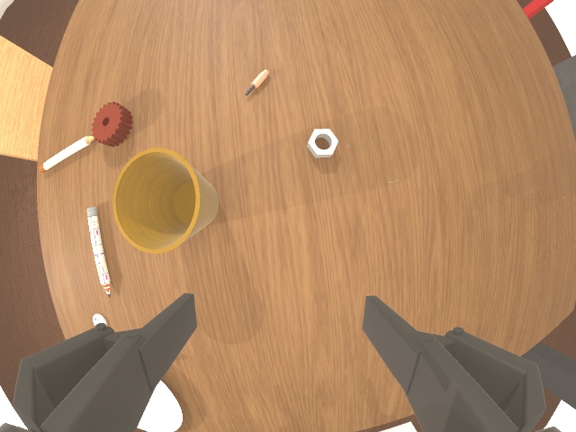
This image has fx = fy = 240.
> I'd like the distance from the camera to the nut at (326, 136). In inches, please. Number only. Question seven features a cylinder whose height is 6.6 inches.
8.8
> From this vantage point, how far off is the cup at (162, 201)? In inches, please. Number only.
8.1
